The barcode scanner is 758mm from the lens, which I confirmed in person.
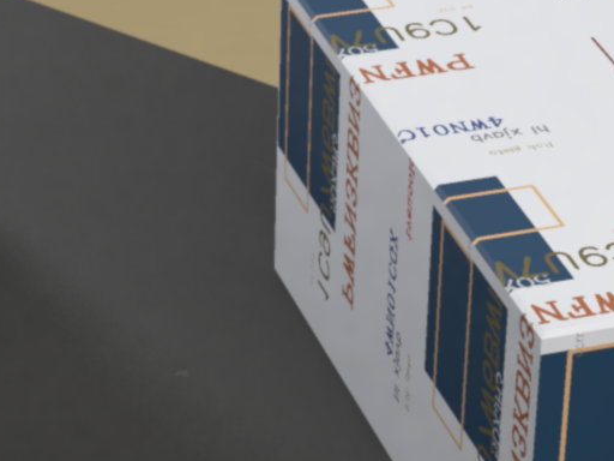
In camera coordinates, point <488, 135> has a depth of 515mm.
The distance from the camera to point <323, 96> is 550mm.
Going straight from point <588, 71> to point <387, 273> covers 48mm.
